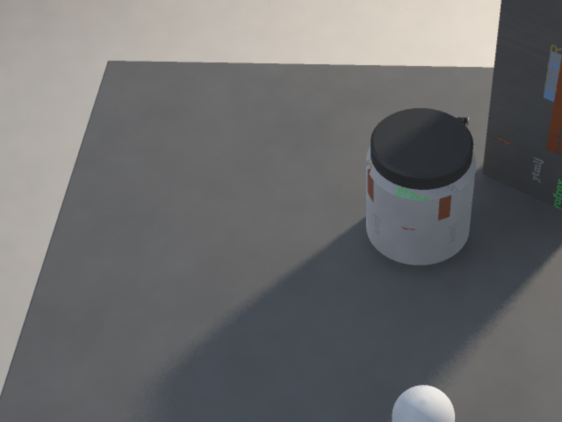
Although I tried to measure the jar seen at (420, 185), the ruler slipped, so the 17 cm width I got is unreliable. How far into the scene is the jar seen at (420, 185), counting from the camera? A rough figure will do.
~71 cm
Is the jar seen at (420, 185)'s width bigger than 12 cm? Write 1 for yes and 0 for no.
0
